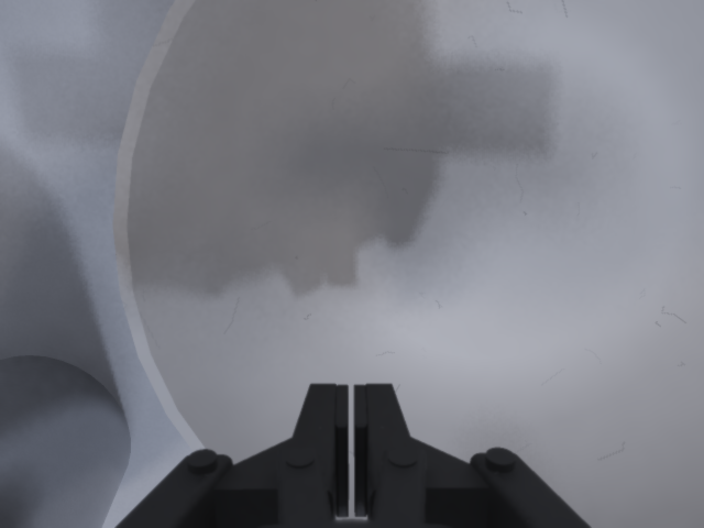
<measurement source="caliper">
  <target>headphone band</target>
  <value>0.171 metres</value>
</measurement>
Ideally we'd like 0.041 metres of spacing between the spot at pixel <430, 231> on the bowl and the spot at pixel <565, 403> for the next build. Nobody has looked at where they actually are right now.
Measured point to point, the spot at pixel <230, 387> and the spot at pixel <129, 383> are 0.046 metres apart.
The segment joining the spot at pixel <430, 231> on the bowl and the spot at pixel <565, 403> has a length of 0.063 metres.
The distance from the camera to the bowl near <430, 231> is 0.164 metres.
